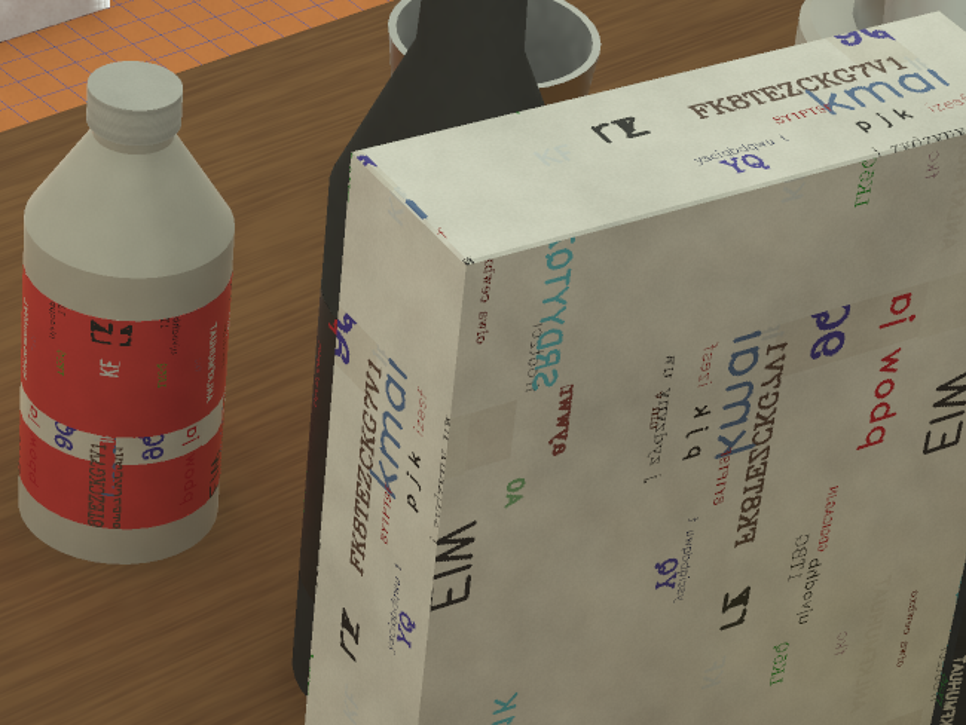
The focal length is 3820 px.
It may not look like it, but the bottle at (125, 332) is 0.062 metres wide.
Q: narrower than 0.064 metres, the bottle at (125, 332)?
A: yes
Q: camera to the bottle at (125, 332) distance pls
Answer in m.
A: 1.15 metres
